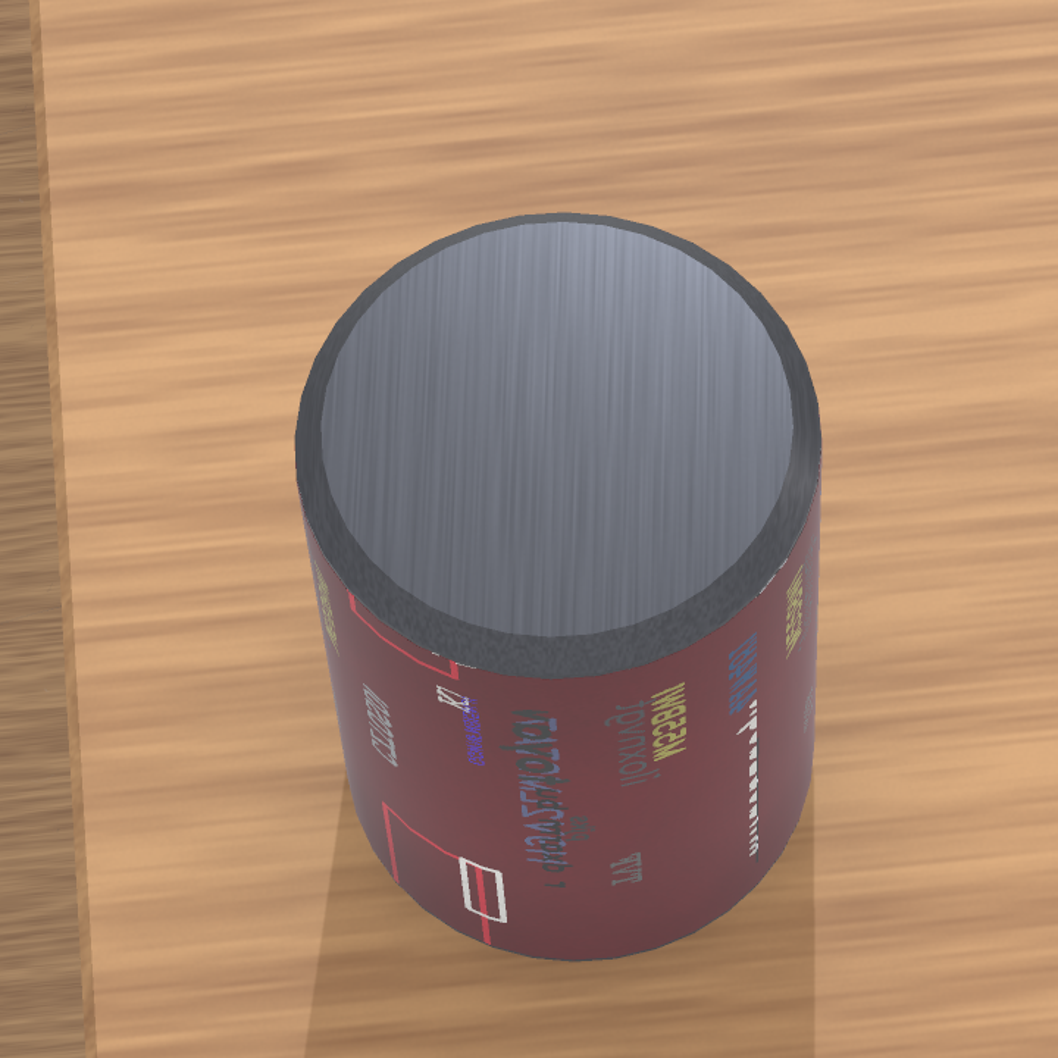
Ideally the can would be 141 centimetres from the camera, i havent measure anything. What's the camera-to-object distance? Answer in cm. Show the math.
Real size: about 7.1 cm
Opposite edges: (318, 604), (818, 569)
Size in pixels = sqrt((818 - 318)^2 + (604 - 569)^2) = 501 px
Focal length: about 4980 px
Distance = focal length * real size / size in pixels = 4980 * 7.1 / 501 = 70.6 cm
